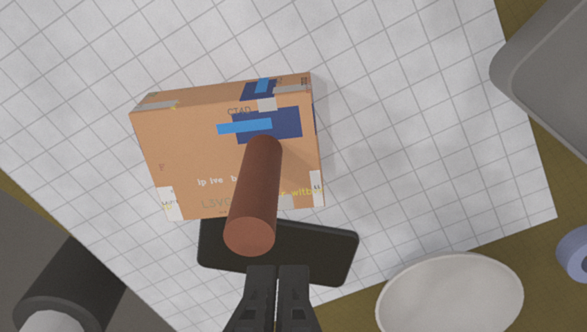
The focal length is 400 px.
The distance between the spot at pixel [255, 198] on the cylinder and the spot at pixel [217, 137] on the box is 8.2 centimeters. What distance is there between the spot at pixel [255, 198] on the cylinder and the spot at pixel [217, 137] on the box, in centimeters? I'll go with the given 8.2 centimetres.
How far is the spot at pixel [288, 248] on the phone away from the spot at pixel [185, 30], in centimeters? Straight line: 20.2 centimetres.
